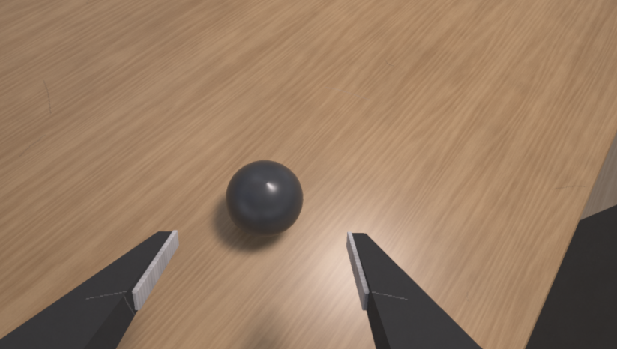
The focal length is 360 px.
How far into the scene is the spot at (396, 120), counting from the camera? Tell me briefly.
I'd say 24.5 centimetres.

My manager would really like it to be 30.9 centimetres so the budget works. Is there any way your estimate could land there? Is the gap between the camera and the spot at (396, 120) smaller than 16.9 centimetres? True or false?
false

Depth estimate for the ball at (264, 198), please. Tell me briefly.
Depth: 16.6 centimetres.

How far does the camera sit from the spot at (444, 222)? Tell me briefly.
About 21.5 centimetres.

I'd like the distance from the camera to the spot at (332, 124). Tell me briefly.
Maybe 23.7 centimetres.

